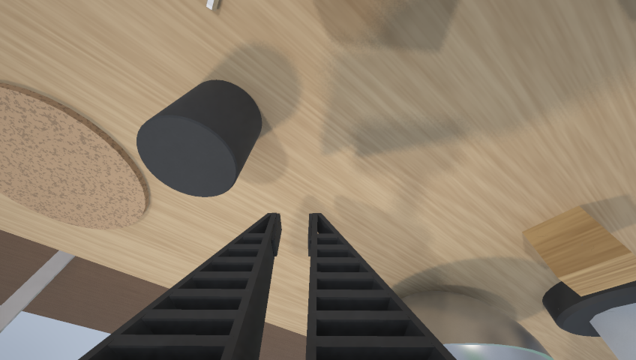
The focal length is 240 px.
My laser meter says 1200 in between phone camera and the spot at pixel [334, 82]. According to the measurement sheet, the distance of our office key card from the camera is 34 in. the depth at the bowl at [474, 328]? It's roughly 6.1 in from the lens.
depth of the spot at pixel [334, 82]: About 4.1 in, going by the photo. Is 1200 in a typo?
